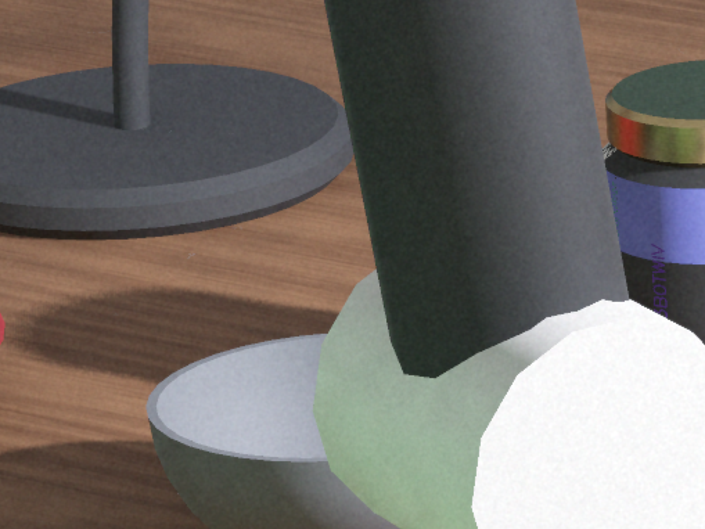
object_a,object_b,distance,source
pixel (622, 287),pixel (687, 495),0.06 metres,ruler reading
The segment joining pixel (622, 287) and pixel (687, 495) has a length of 0.06 metres.
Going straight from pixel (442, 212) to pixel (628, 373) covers 0.07 metres.
